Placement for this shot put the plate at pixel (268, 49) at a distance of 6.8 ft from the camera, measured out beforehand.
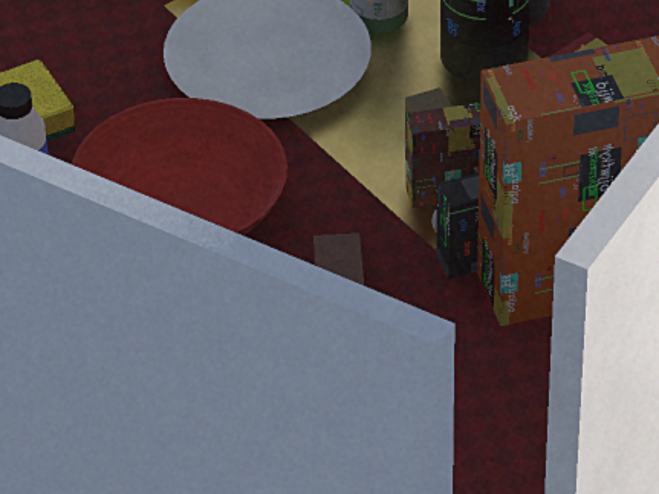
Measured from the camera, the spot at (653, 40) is 6 ft away.
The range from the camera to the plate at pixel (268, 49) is 6.8 ft.
